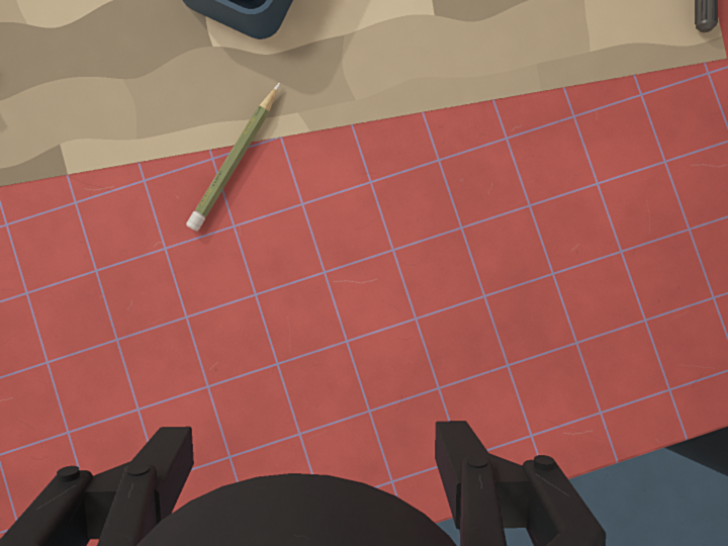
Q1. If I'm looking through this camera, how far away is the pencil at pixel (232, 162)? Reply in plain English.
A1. Seen from the camera, the pencil at pixel (232, 162) lies at a depth of 446 millimeters.

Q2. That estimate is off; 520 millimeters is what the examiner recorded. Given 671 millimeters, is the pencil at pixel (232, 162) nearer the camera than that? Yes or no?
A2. Yes.

